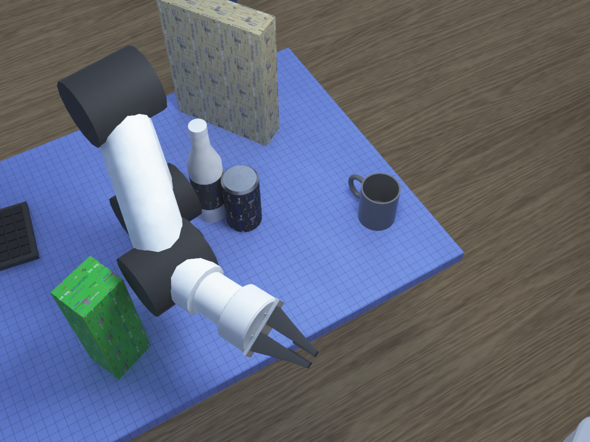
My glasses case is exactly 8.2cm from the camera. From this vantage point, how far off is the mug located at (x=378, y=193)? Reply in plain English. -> Relative to the camera, the mug located at (x=378, y=193) sits at a depth of 126.6cm.
